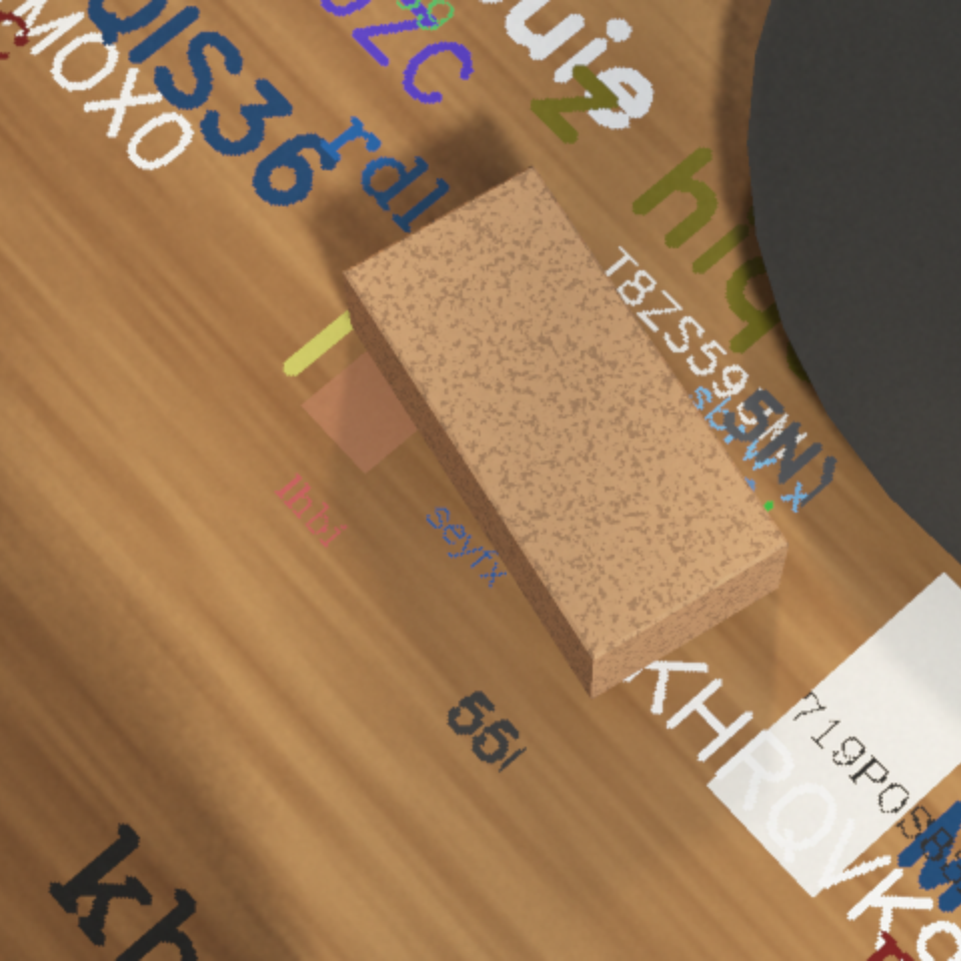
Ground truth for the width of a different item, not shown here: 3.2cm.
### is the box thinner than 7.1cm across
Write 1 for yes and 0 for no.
1

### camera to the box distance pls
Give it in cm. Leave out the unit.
64.8

